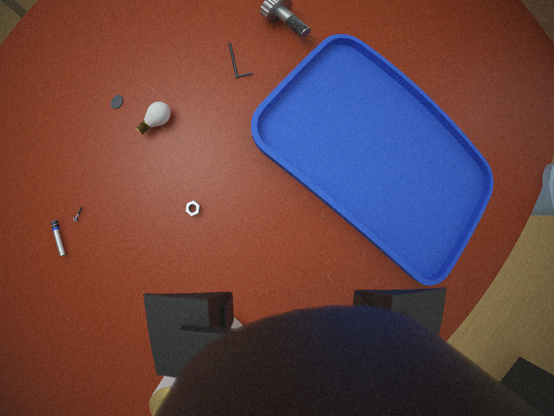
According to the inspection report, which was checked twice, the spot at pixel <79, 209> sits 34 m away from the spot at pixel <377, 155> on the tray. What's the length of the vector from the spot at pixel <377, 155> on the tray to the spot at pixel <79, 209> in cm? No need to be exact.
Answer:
That 34 m doesn't fit this picture. I'd estimate 34 cm.
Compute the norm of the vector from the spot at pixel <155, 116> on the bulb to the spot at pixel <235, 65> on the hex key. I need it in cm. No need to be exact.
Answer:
10 cm
